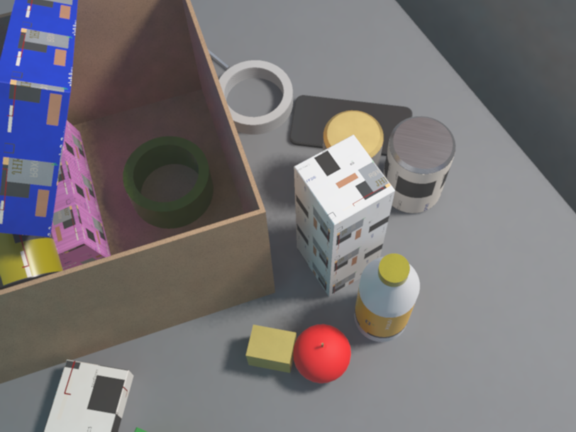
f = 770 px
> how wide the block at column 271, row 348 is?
around 1.9 in
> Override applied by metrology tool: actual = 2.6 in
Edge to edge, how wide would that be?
2.6 in
